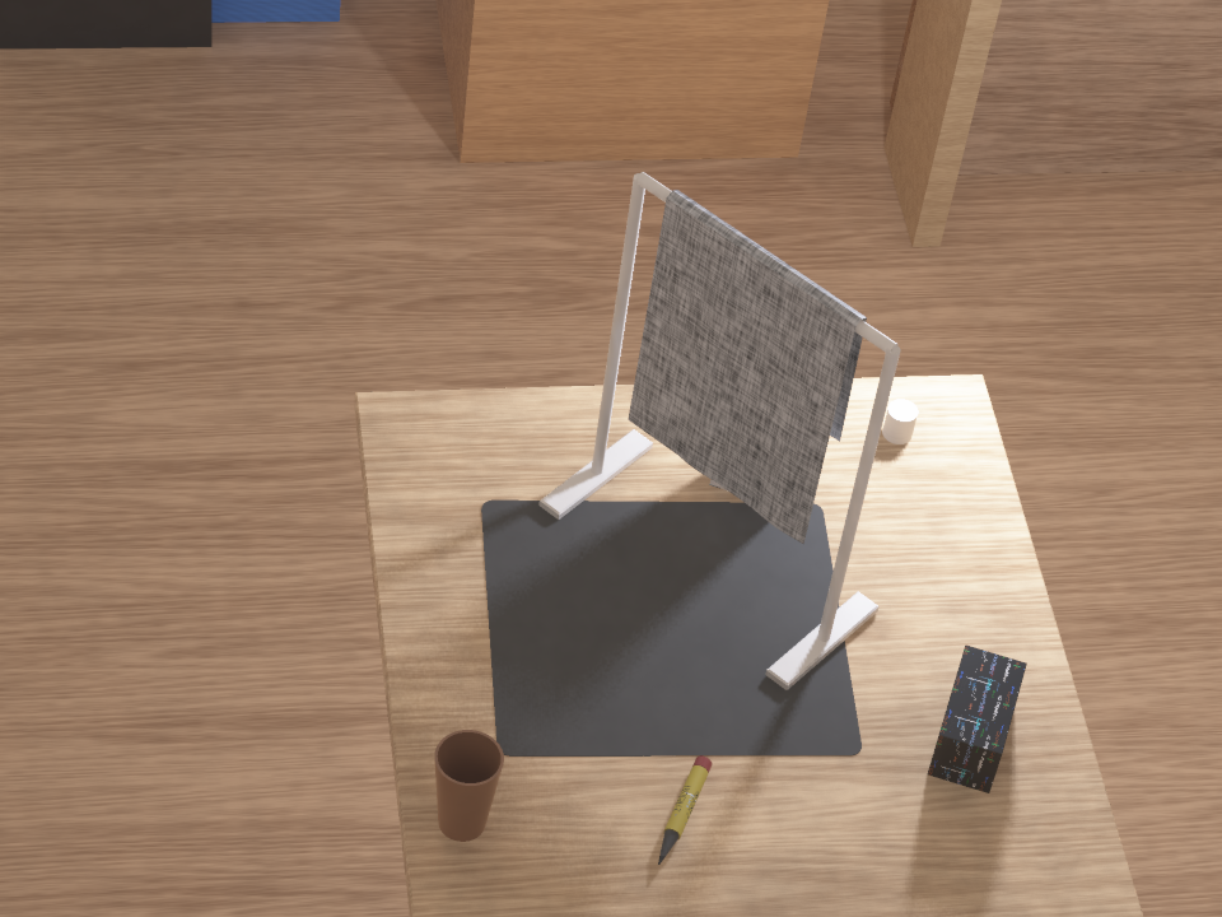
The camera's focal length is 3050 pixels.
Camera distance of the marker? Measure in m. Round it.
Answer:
~3.1 meters
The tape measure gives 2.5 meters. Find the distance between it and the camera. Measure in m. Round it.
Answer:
2.5 meters
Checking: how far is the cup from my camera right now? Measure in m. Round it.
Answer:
~2.5 meters
